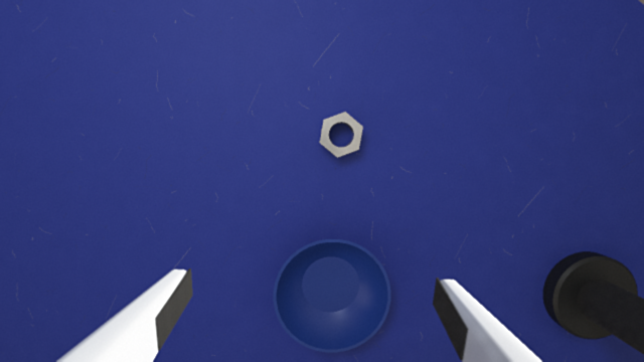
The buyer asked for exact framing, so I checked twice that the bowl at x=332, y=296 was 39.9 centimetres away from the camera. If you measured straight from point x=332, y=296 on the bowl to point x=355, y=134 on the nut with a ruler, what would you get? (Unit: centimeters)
17.6
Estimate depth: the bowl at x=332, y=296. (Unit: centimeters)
39.9
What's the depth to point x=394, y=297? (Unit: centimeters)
40.5
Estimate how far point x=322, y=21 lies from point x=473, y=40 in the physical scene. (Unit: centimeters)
15.7
